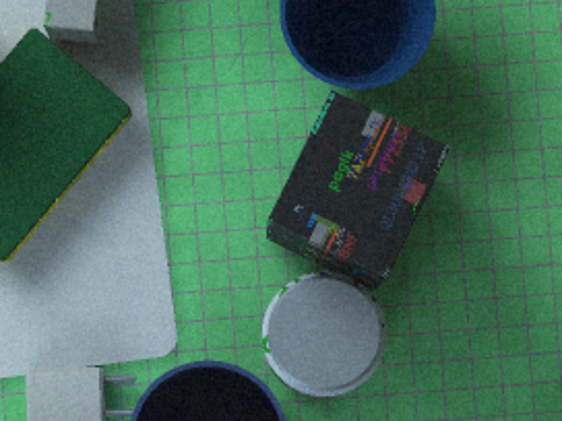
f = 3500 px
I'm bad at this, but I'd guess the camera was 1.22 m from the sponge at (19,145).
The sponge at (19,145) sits 1.95 m from the camera.
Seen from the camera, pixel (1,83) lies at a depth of 1.96 m.
